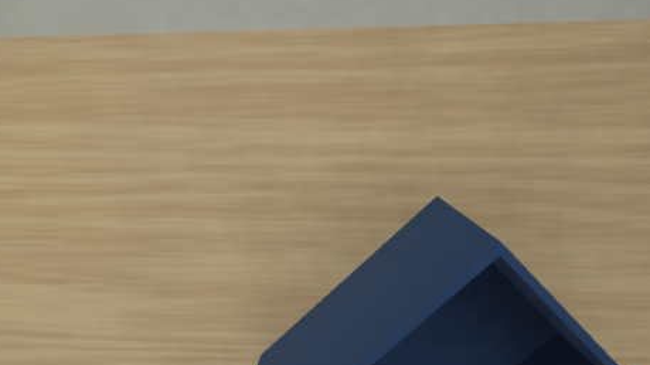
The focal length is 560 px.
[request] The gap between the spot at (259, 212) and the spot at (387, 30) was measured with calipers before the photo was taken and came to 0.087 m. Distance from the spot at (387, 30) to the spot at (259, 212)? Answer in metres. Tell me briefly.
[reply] It's 0.087 m.
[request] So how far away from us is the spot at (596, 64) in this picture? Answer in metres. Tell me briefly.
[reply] The depth is 0.22 m.
